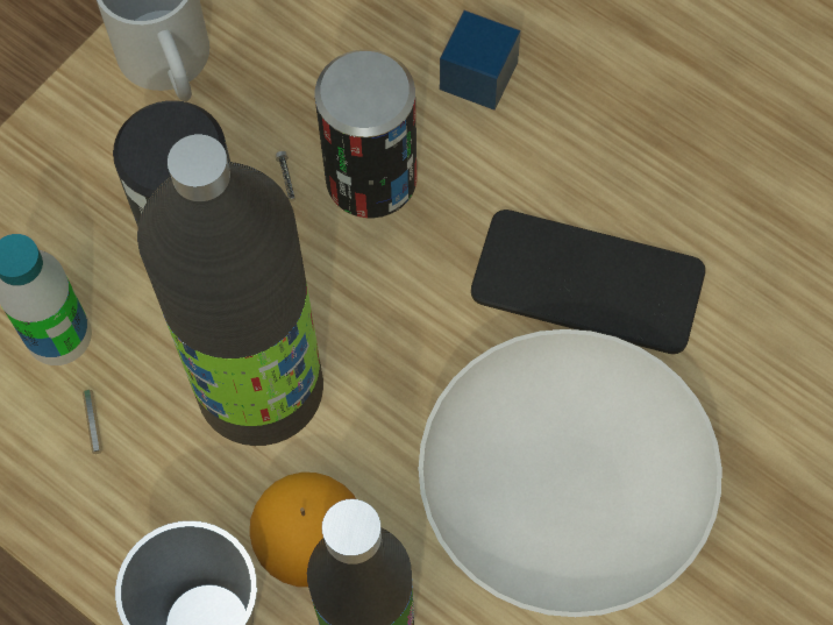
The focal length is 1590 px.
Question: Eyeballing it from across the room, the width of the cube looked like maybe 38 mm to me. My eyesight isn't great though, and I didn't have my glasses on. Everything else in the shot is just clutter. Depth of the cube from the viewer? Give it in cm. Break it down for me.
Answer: True size ≈ 5.0 cm
Edge pixels: (446, 47), (511, 72)
Size in the image = √((511 - 446)² + (72 - 47)²) = 70 px
Distance = focal length × true size / size in the image = 1590 × 5.0 / 70 = 113.6 cm
